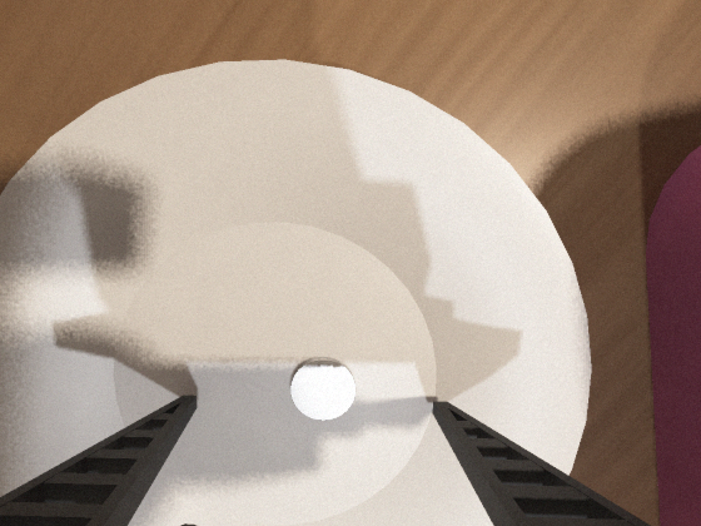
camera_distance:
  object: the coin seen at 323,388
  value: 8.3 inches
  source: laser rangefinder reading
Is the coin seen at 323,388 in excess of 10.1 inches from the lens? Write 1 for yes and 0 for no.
0
